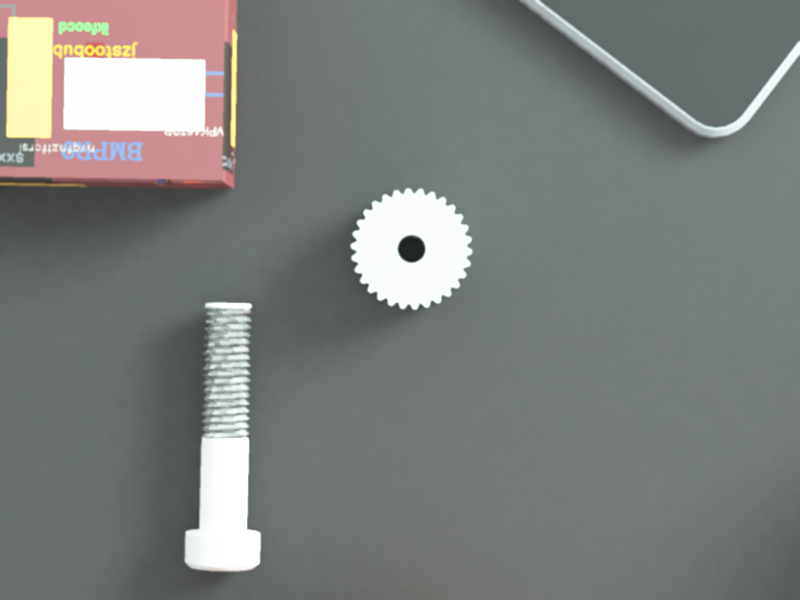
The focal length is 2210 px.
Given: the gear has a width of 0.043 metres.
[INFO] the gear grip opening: 0.043 metres
